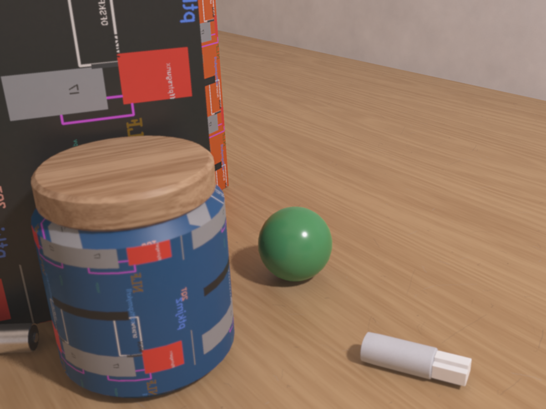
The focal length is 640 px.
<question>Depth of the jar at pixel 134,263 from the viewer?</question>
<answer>About 25.1 centimetres from the camera.</answer>
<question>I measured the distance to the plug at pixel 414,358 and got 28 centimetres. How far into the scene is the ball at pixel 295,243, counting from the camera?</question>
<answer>The camera is 33.9 centimetres from the ball at pixel 295,243.</answer>
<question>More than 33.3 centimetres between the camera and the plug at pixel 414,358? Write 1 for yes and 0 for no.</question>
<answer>0</answer>
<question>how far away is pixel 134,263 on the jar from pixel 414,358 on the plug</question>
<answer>Straight line: 12.8 centimetres.</answer>
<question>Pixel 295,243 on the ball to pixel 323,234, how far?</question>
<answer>1.8 centimetres</answer>
